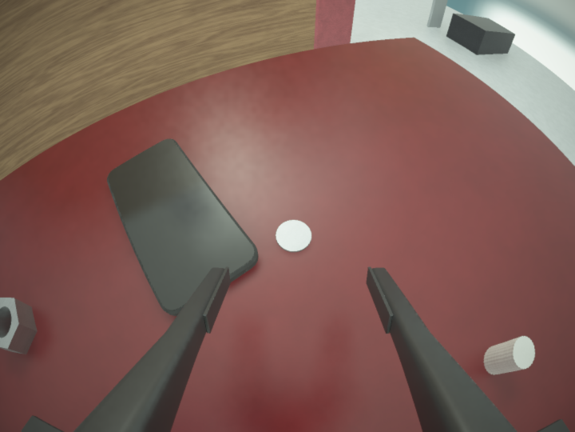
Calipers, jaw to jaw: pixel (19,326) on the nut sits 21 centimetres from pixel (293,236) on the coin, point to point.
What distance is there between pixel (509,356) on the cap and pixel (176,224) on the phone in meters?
0.225 m
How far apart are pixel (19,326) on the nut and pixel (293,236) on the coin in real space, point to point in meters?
0.21 m
